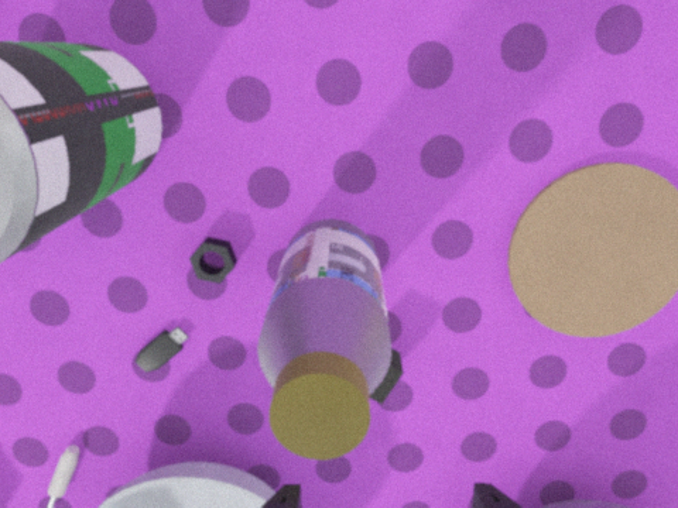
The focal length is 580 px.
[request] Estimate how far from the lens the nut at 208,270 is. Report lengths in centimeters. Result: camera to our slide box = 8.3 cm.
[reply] around 28.9 cm
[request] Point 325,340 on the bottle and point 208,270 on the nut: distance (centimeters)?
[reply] around 12.3 cm
